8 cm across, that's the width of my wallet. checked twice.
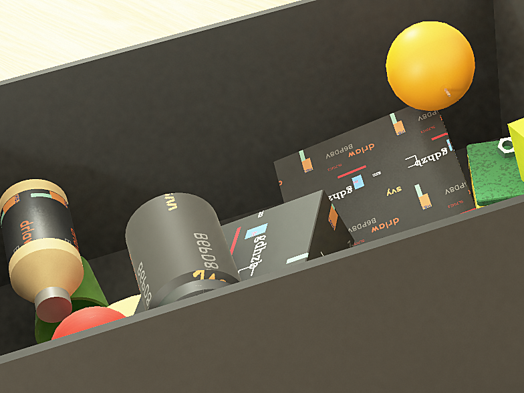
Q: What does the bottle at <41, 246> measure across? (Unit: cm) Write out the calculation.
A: Depth ~ 104.8 cm
Endpoints: (6, 258), (77, 244)
Size in pixels = sqrt((77 - 6)**2 + (258 - 244)**2) = 72 px
Focal length ~ 1190 px
True size = depth * size in pixels / focal length = 104.8 * 72 / 1190 = 6.3 cm
